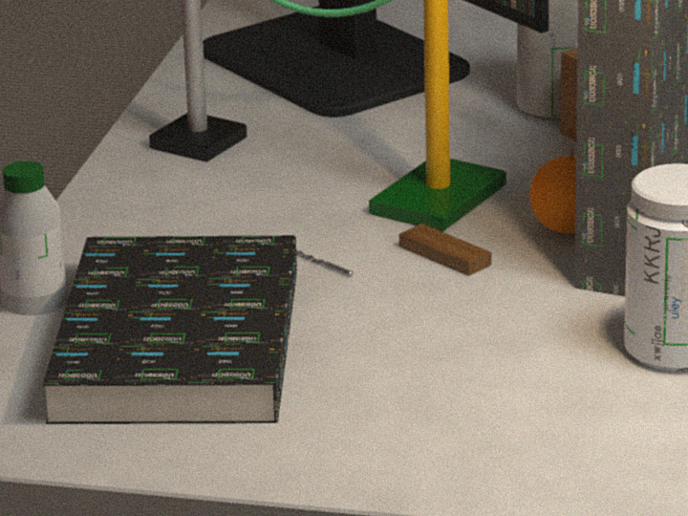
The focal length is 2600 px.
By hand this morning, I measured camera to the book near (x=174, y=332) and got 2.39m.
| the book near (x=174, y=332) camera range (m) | 2.39 |
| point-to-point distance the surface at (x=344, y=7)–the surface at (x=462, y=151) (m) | 0.3 |
